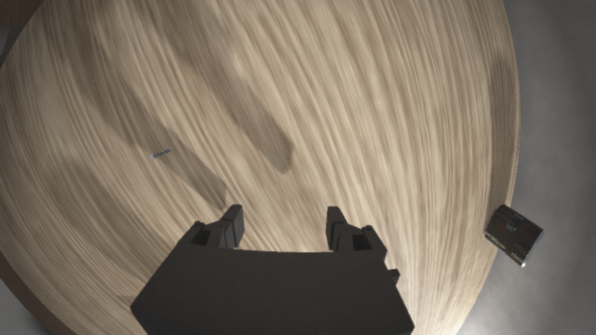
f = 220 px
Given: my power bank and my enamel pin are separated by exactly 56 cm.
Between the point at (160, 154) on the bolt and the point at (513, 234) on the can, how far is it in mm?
474 mm
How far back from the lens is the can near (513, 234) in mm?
216 mm
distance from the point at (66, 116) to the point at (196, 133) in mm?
137 mm
